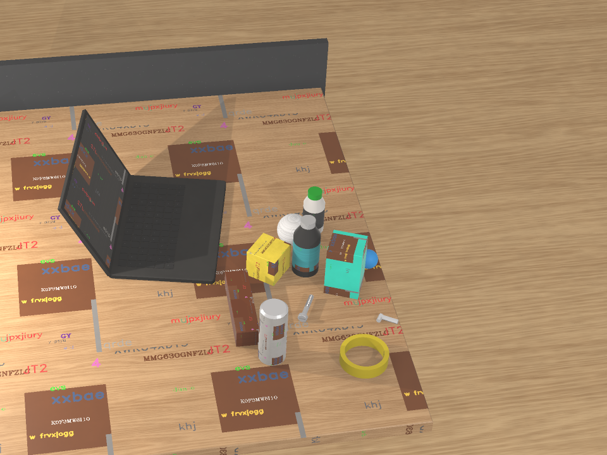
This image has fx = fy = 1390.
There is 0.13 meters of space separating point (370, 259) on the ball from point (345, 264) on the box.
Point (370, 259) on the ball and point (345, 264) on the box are 0.13 meters apart.
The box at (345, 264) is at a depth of 3.18 meters.
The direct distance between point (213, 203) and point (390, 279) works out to 1.11 meters.
